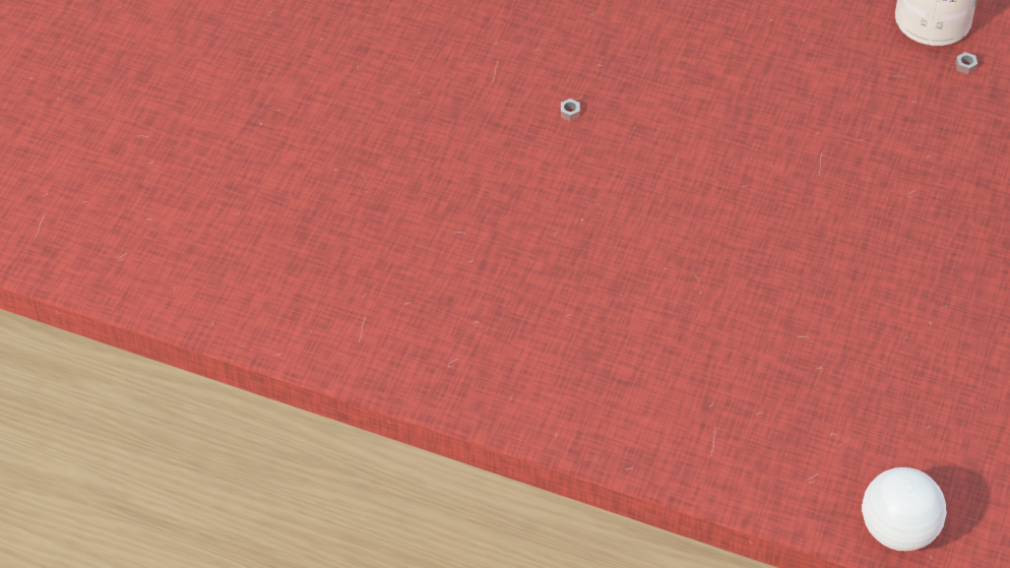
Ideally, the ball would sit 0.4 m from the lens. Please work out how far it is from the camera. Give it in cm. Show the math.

Real size ~ 4.6 cm
Endpoints: (863, 509), (945, 509)
Size in the image = 945 - 863 = 82 px
Focal length ~ 2290 px
Distance = focal length * real size / size in the image = 2290 * 4.6 / 82 = 128.5 cm
